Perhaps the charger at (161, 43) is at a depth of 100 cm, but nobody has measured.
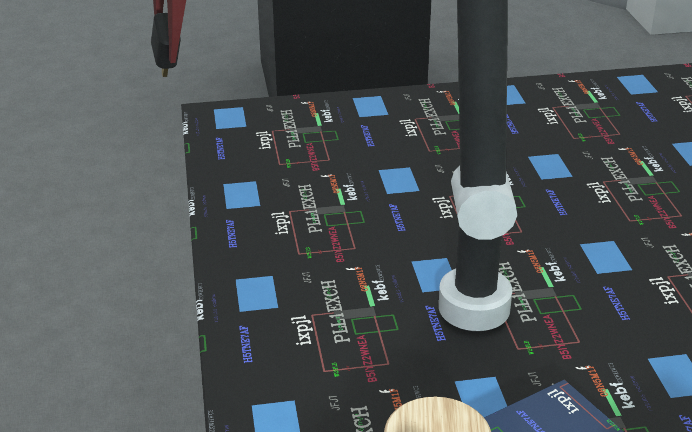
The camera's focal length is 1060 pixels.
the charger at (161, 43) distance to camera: 92.1 cm.
